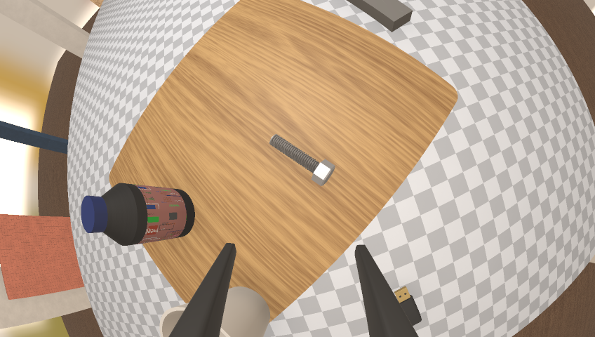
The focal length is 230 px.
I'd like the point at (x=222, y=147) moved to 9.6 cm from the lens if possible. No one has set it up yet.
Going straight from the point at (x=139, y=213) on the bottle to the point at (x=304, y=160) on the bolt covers 15 cm.
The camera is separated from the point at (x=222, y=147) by 23.1 cm.
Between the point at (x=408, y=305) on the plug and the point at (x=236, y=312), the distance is 14.9 cm.
